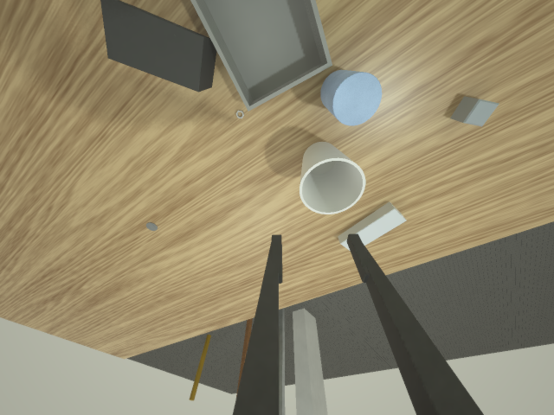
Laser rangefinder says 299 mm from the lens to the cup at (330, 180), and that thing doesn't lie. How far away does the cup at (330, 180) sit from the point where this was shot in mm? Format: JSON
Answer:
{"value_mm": 299}
